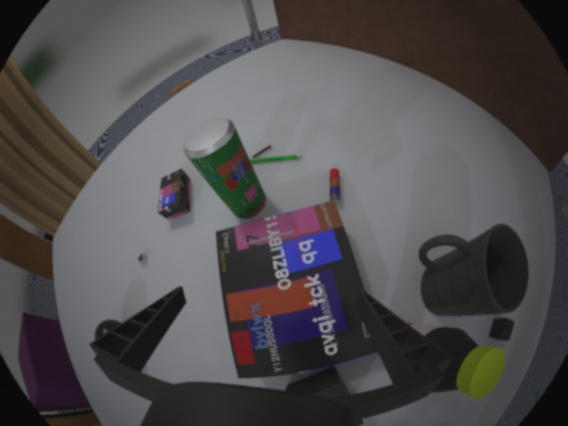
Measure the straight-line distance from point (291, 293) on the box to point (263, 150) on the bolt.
about 23 cm
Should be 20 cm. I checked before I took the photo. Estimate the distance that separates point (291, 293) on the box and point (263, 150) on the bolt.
20 cm
